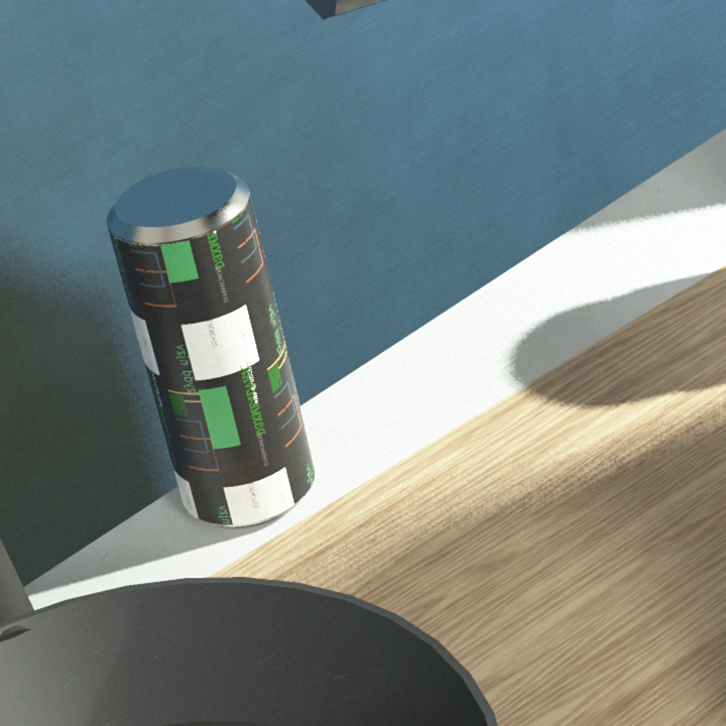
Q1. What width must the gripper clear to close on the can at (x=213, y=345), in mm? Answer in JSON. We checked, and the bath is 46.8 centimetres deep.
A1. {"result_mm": 52}

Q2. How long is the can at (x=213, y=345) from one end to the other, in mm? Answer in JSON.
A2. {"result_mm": 140}

